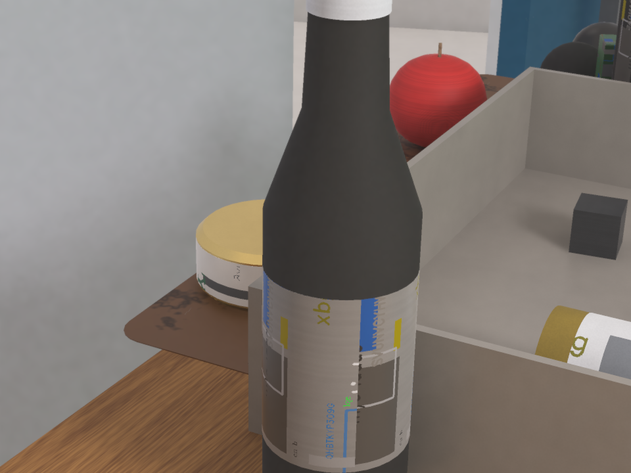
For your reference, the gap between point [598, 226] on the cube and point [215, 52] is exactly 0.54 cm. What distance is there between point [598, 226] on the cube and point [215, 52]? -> That 0.54 cm doesn't fit this picture. I'd estimate 0.54m.
